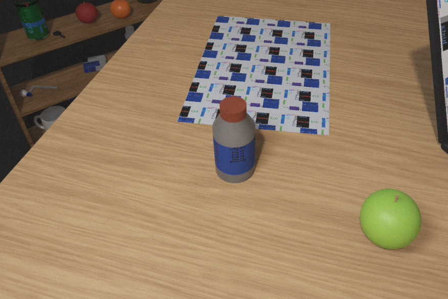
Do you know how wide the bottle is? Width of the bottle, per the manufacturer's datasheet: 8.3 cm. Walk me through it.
Real size = 8.3 cm, as given
There's nothing to calculate: the width is 8.3 cm.
